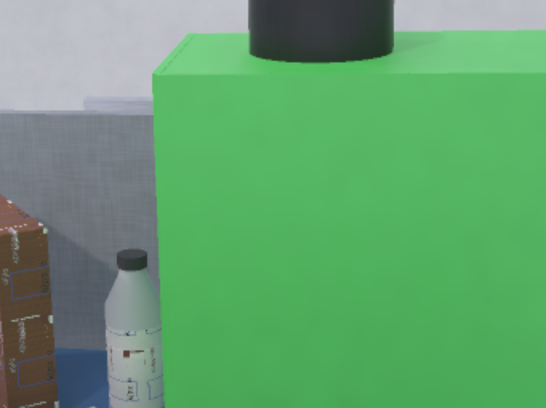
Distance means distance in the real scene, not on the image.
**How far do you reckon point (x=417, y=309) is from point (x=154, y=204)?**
The direct distance between point (x=417, y=309) and point (x=154, y=204) works out to 548 mm.

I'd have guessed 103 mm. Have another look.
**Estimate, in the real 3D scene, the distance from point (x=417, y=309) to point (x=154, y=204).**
In the real scene, point (x=417, y=309) and point (x=154, y=204) are separated by 548 mm, point to point.

